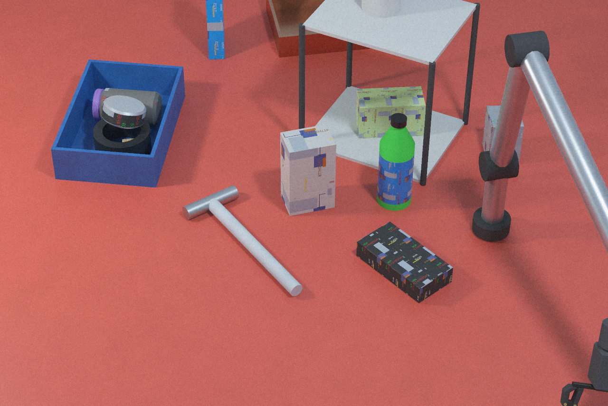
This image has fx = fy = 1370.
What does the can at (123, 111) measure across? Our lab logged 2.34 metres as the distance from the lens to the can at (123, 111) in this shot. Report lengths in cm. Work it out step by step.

Distance from the camera = 234.0 cm (as stated)
Edges: (102, 107), (145, 116)
Size in pixels = sqrt((145 - 102)^2 + (116 - 107)^2) = 44 px
True size = distance from the camera * size in pixels / focal length = 234.0 * 44 / 1370 = 7.5 cm
